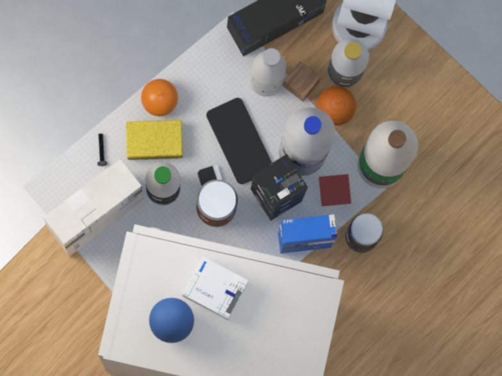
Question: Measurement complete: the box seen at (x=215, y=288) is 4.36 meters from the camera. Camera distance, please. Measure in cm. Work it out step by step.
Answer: Depth: about 436.0 cm (given)
Answer: 436.0 cm
